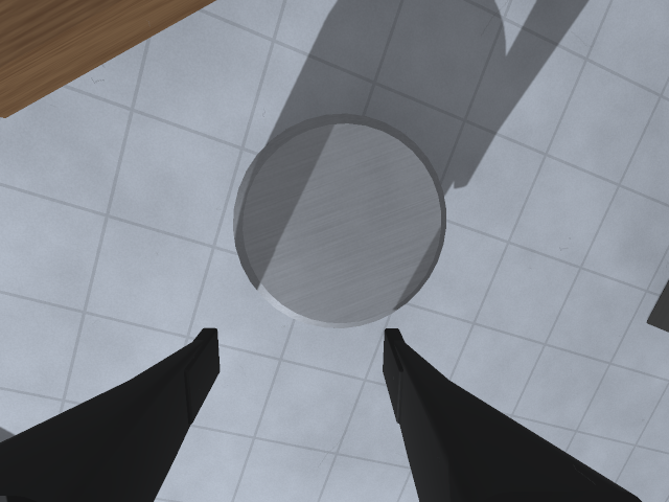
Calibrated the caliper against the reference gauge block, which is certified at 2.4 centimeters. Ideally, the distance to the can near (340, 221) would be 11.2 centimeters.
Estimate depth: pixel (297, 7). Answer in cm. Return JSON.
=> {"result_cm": 15.1}
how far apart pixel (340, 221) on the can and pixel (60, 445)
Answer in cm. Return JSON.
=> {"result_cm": 10}
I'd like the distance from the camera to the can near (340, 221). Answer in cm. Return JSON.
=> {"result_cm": 13.7}
